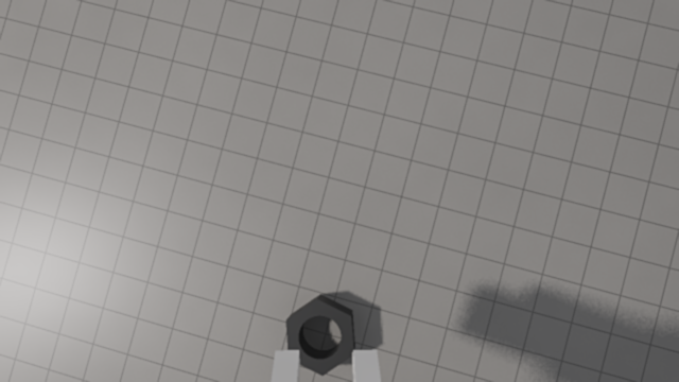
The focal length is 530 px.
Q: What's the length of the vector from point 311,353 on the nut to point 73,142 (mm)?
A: 136 mm
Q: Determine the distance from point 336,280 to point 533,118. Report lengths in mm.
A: 105 mm
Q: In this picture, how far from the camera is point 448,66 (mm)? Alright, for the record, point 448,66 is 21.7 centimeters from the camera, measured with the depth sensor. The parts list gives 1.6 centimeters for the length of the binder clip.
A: 217 mm
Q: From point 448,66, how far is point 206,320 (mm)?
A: 145 mm
